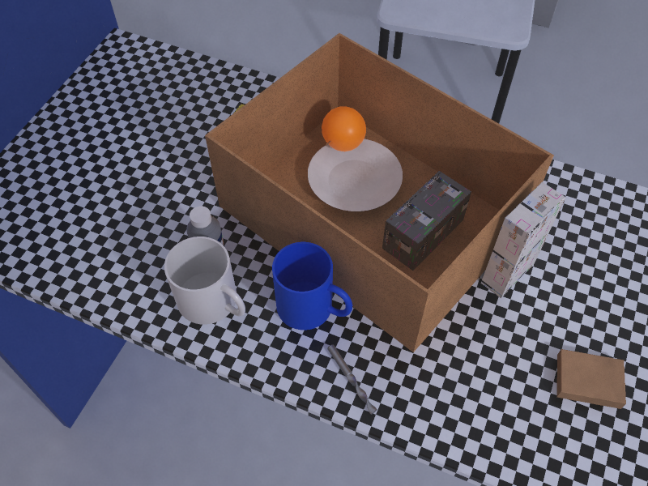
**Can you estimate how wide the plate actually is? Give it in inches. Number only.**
6

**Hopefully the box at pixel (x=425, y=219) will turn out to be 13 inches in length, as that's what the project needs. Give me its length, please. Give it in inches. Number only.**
6

